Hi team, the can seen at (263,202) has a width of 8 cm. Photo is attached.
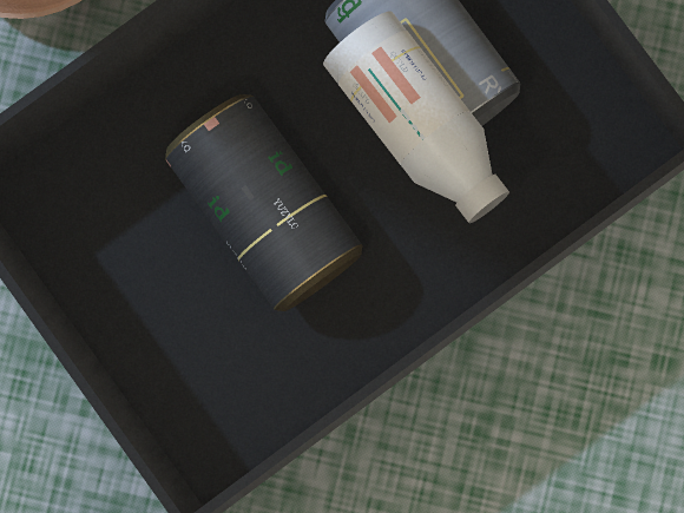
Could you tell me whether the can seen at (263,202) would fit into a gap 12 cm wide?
Yes.

